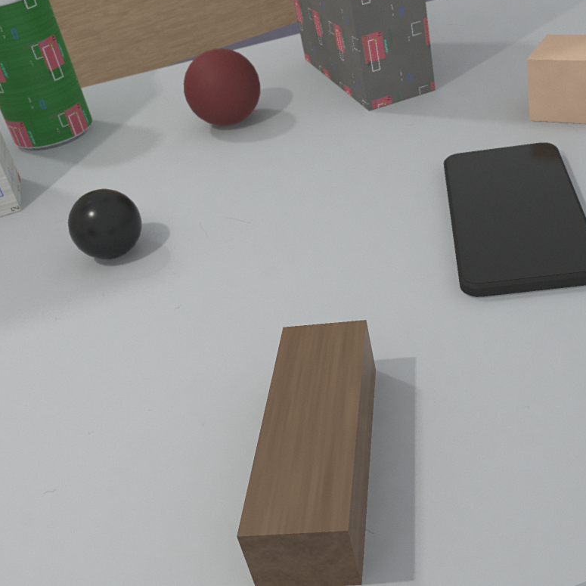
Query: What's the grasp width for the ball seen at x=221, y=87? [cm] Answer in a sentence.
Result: It's about 5.7 centimetres across.
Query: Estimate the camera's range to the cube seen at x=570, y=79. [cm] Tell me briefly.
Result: About 53.9 centimetres.
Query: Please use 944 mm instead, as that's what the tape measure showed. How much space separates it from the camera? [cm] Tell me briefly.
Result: 94.4 centimetres from the camera.
